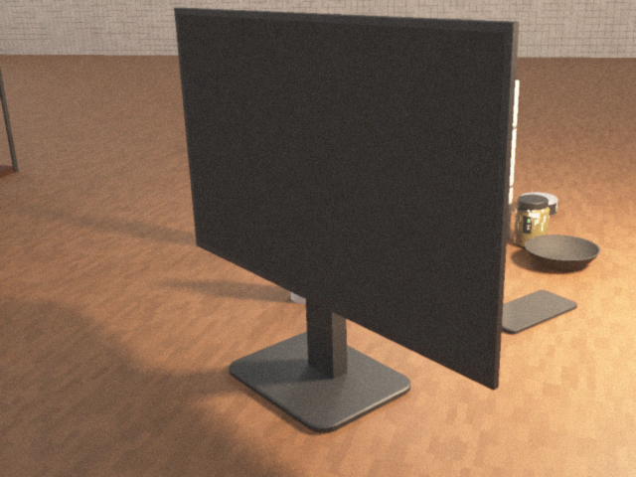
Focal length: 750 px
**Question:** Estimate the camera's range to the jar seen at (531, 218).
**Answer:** ~1.443 metres

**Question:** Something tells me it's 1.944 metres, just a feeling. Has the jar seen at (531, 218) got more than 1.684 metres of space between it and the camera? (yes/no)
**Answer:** No

